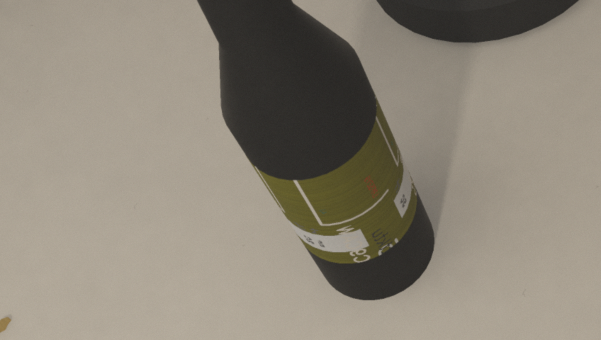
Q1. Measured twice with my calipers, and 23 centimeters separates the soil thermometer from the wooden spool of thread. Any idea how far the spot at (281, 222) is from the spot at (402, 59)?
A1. 11.5 centimeters

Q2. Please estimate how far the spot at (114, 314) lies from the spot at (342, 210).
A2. 17.2 centimeters

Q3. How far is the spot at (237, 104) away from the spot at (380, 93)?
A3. 19.3 centimeters

